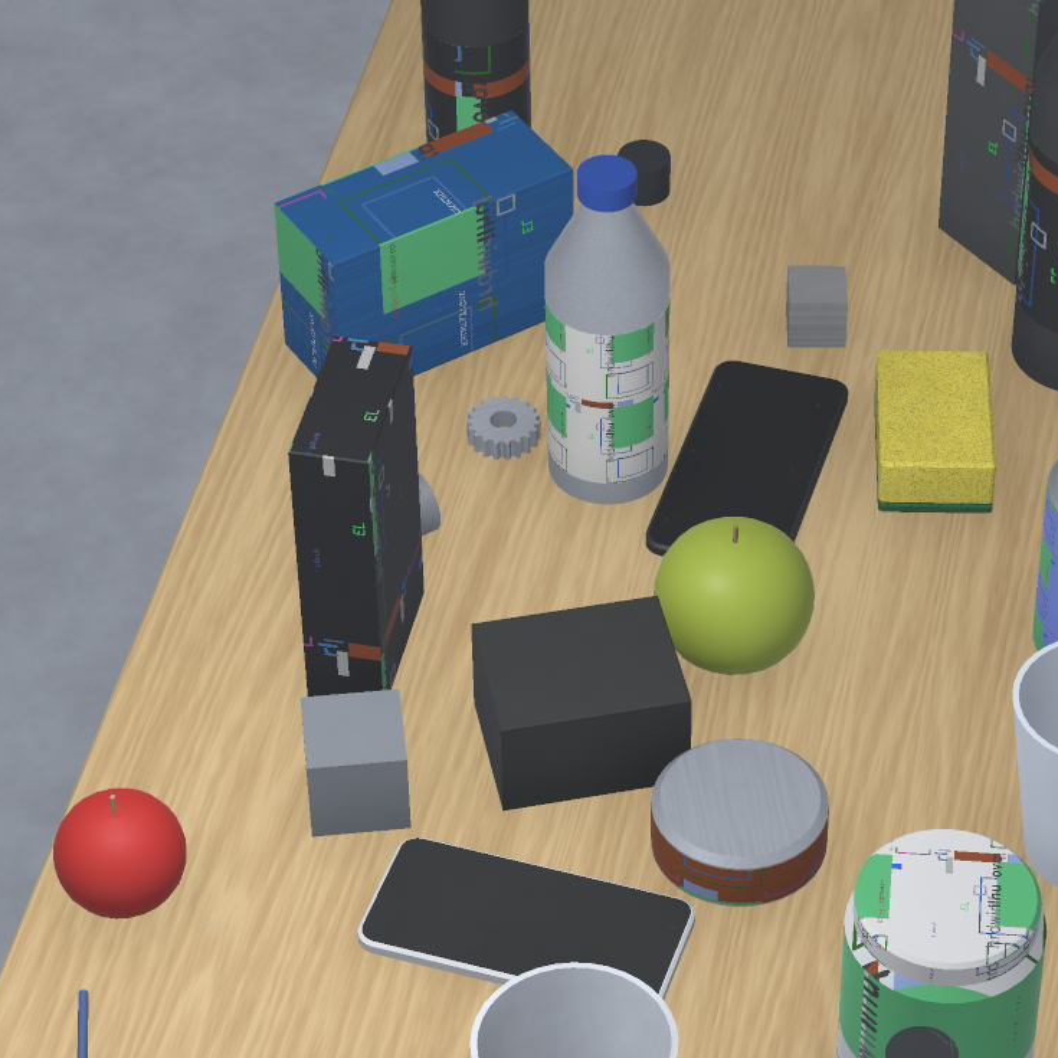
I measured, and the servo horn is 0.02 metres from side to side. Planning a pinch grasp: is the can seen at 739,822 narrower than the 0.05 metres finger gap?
nope
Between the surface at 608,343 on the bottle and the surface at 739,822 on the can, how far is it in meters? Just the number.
0.28
